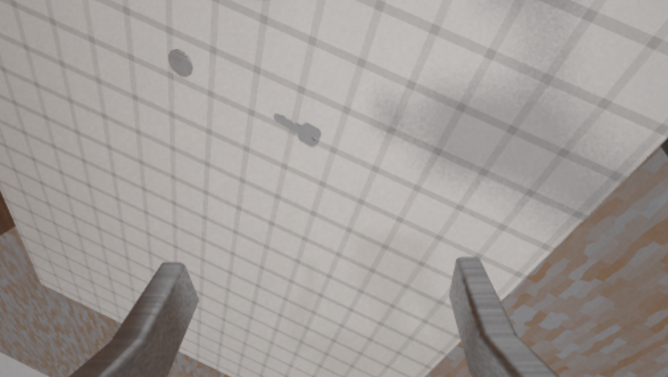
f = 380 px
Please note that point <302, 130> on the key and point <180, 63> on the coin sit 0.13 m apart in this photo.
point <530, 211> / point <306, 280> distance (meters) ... 0.28
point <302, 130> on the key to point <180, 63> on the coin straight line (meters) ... 0.13
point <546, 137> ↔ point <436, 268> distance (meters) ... 0.18
